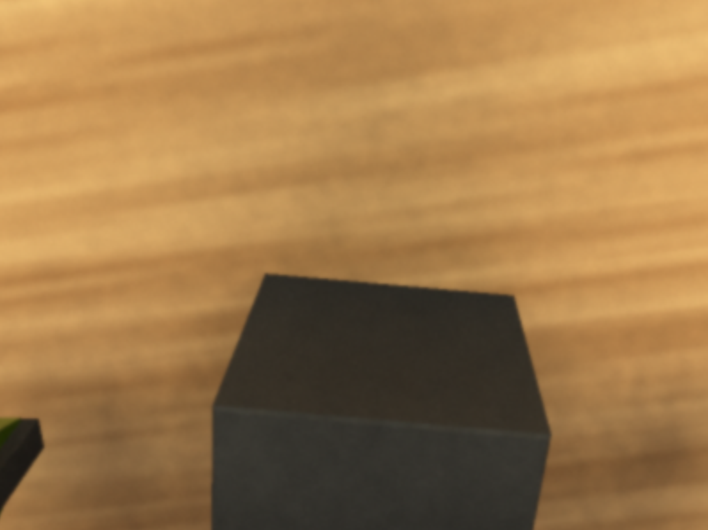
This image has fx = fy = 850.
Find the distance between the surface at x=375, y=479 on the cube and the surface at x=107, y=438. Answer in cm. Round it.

6cm

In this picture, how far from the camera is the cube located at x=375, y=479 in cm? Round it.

9cm

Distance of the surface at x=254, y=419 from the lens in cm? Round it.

9cm

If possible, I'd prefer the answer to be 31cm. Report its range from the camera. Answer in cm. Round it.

9cm

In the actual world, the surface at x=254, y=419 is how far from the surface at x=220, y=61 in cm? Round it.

5cm

